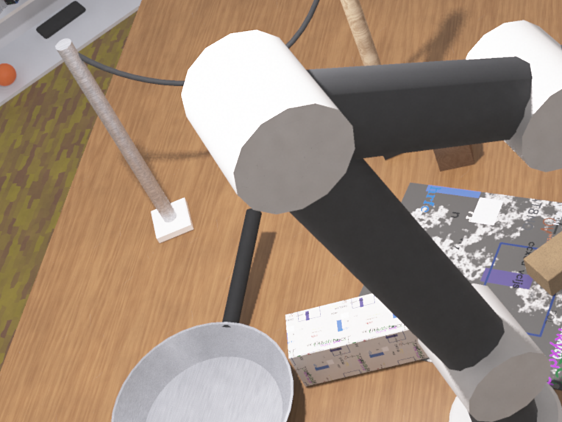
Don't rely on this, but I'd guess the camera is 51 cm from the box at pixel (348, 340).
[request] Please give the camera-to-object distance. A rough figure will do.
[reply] Depth: 134 cm.
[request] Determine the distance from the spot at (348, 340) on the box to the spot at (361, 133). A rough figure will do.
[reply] Just about 53 cm.
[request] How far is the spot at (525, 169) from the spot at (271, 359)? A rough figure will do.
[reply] I'd say 43 cm.
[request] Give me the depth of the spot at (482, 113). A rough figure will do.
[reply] The depth is 93 cm.
